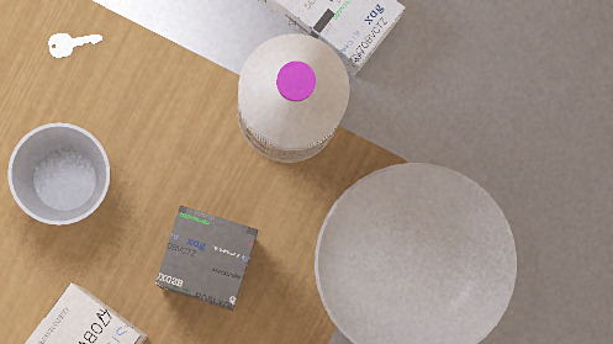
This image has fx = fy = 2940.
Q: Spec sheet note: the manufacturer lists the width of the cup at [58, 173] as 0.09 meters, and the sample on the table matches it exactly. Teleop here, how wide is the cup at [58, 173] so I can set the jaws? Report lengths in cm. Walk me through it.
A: True size = 9.0 cm (given)
There's nothing to calculate: the width is 9.0 cm.
